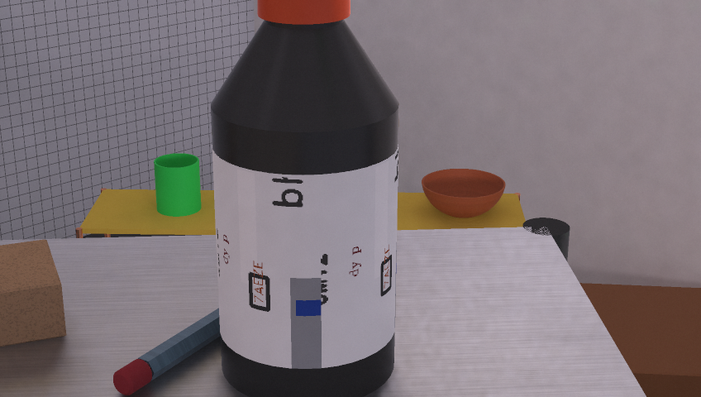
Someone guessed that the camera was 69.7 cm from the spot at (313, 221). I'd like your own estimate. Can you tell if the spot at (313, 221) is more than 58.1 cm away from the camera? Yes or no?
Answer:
no
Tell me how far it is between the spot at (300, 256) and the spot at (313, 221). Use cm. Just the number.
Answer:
1.3
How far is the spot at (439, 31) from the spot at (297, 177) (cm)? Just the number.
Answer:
351.4
